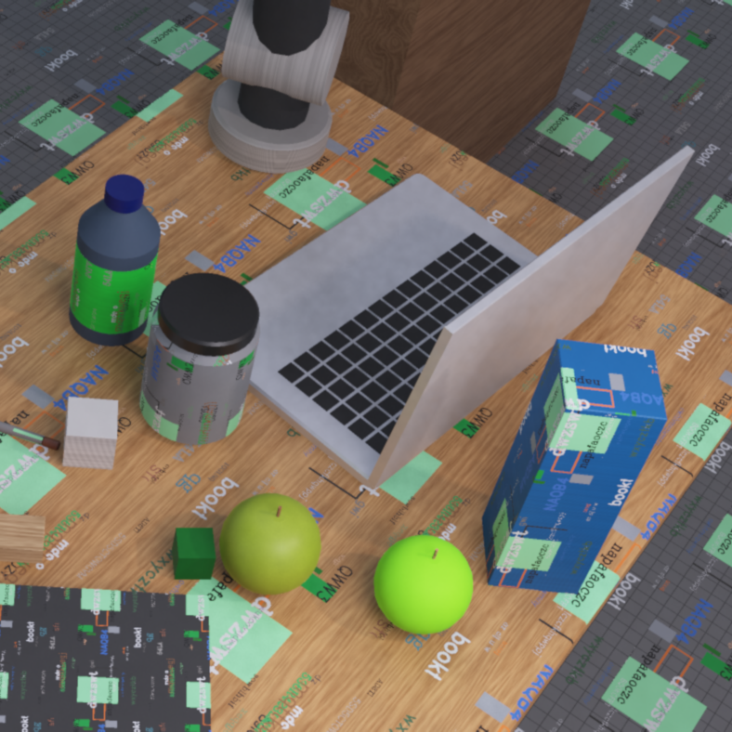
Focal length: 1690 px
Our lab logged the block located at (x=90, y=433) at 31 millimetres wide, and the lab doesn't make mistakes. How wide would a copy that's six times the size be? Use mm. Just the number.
186

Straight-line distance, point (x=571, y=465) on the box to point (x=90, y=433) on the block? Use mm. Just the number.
291

